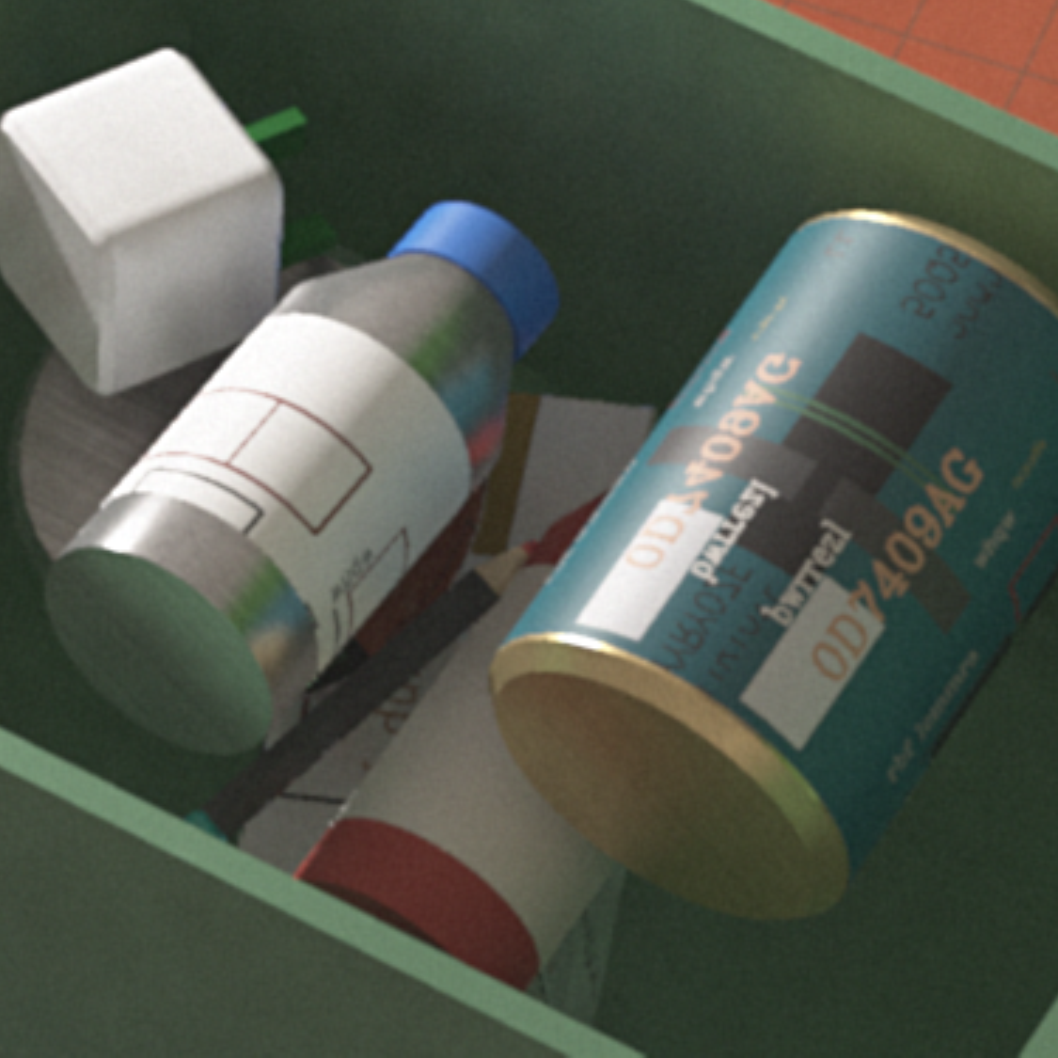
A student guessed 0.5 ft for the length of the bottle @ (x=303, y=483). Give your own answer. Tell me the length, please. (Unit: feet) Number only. 0.4
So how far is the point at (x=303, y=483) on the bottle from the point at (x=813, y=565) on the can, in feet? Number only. 0.3
